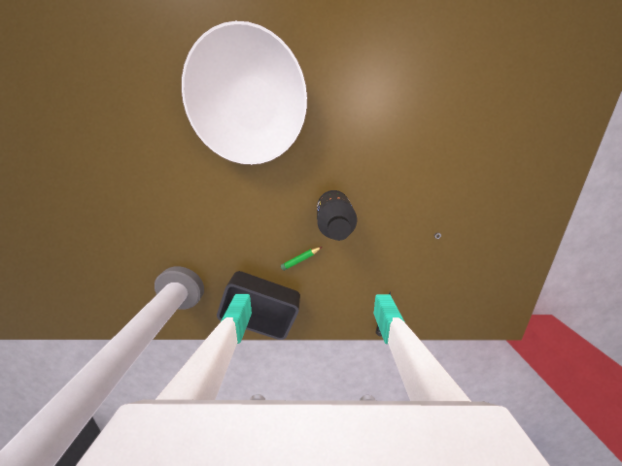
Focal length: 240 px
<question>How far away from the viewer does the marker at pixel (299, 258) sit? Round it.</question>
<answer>44 cm.</answer>
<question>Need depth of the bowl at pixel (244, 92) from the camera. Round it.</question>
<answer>35 cm.</answer>
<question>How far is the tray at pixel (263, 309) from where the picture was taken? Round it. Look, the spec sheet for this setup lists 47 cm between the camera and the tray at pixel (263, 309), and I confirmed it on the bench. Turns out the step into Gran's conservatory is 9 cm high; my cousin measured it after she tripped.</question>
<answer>47 cm.</answer>
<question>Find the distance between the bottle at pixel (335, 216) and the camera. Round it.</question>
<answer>30 cm.</answer>
